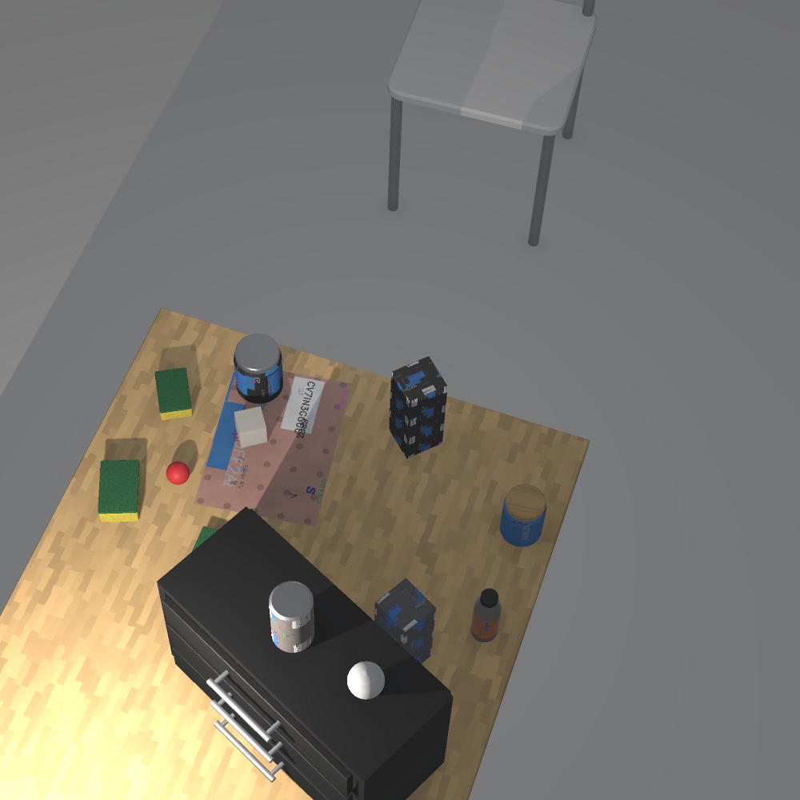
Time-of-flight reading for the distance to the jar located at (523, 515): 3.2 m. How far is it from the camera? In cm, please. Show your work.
Distance from the camera ≈ 320.0 cm (your figure)
There's nothing to calculate: the depth is 320.0 cm.
